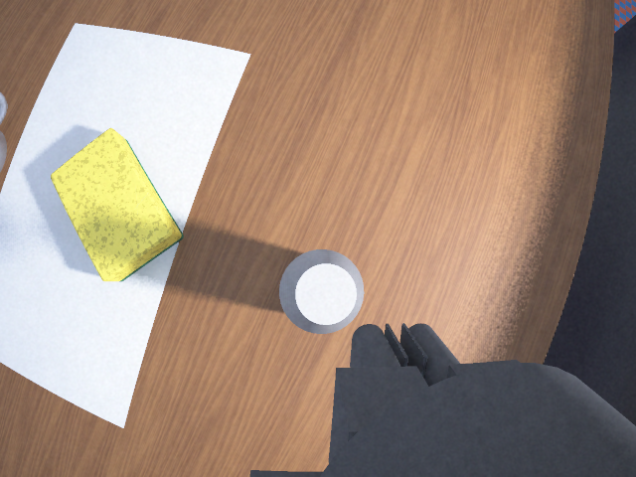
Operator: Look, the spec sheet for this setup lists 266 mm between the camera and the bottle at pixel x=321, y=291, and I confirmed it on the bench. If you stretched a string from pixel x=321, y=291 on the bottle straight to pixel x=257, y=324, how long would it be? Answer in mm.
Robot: 199
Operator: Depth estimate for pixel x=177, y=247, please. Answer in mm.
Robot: 449
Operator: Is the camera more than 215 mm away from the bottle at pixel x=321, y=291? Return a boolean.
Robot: True
